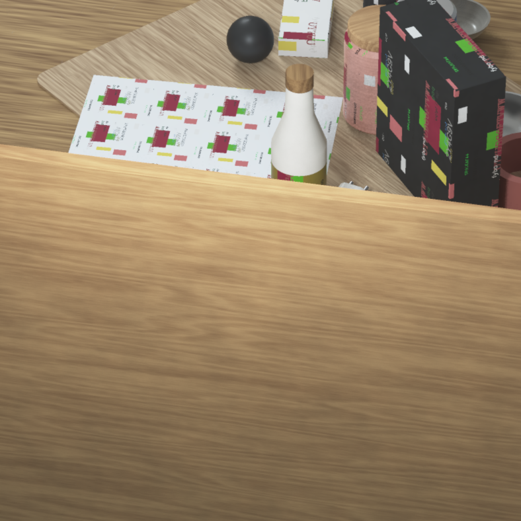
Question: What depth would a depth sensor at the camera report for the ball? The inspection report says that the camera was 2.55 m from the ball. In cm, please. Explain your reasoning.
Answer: Depth ≈ 255.0 cm, as given
There's nothing to calculate: the depth is 255.0 cm.
